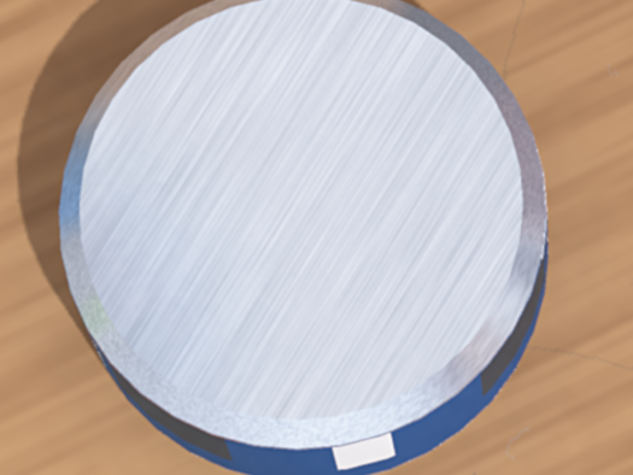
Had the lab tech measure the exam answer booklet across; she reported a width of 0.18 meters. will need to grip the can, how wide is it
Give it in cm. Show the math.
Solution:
Depth: about 68.4 cm
Edge pixels: (88, 329), (532, 132)
Size in pixels = sqrt((532 - 88)^2 + (329 - 132)^2) = 486 px
Focal length: about 3940 px
Physical size = depth * size in pixels / focal length = 68.4 * 486 / 3940 = 8.4 cm
